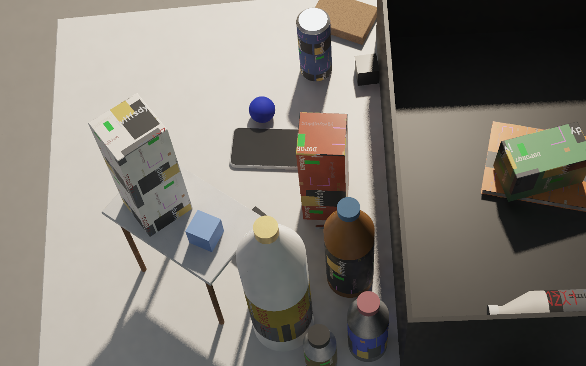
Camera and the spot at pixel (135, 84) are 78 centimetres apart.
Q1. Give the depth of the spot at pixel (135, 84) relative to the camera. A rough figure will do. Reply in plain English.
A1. Using the given value, 78 centimetres.

